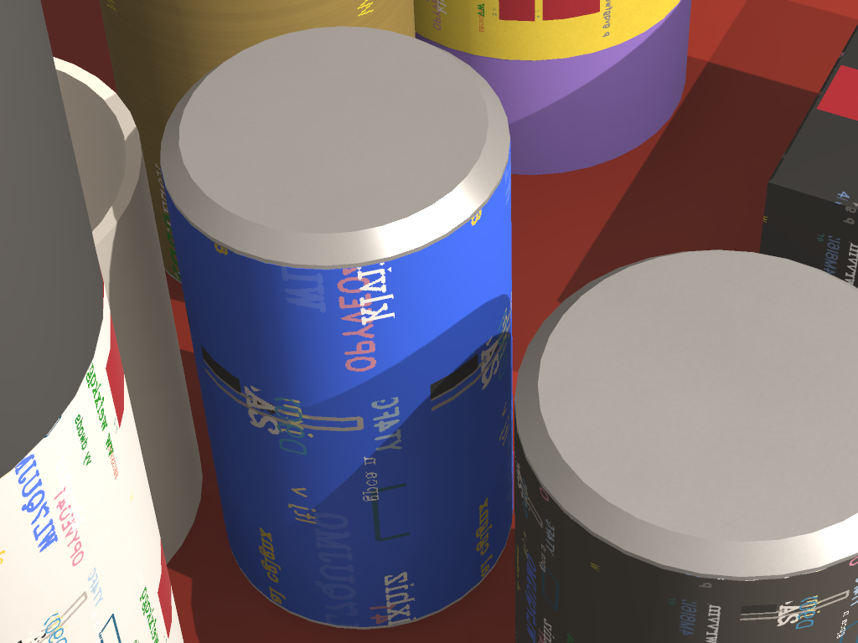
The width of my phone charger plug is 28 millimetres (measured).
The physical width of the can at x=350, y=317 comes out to 64 millimetres.
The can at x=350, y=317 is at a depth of 368 millimetres.
